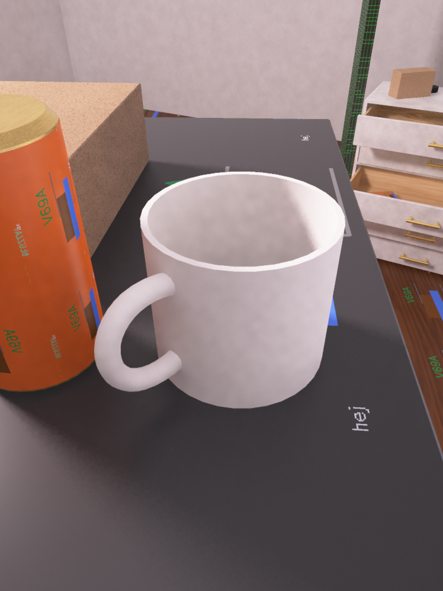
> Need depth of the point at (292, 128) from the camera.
20.3 inches
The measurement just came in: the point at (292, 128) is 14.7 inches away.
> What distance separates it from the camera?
14.7 inches
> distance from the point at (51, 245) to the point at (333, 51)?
81.7 inches
